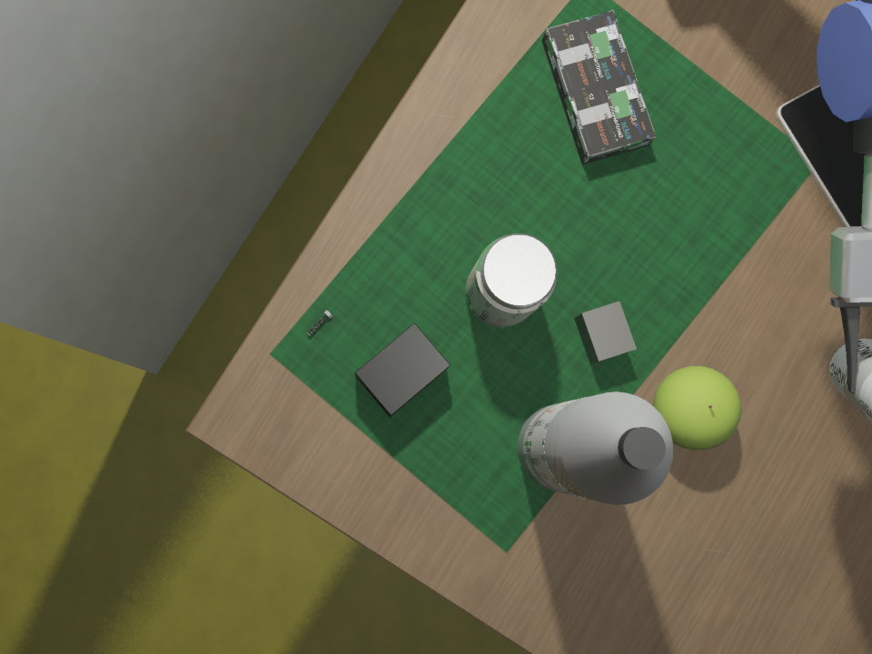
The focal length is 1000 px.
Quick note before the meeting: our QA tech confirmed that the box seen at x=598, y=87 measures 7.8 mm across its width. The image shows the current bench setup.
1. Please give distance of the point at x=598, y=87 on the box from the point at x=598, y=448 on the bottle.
44.3 centimeters.
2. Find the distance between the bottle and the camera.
74.4 centimeters.
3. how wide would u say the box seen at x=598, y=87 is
I think there's been a mix-up: it looks like 7.8 centimeters, not 7.8 mm.
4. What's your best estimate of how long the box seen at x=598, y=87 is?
14.7 centimeters.
